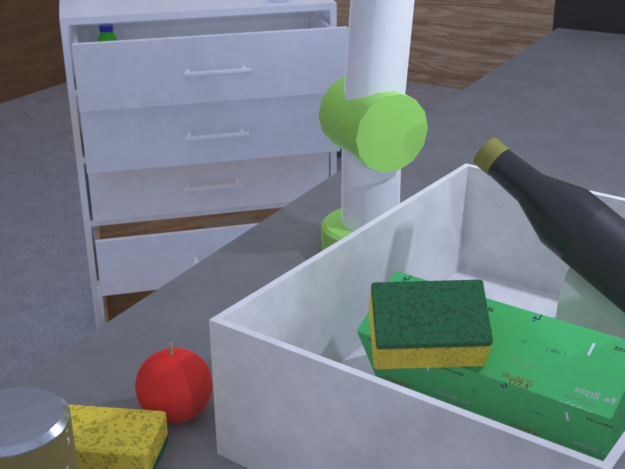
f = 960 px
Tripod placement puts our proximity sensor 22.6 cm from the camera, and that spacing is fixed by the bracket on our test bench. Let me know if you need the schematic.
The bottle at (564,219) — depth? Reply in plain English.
It's about 79.7 cm away.
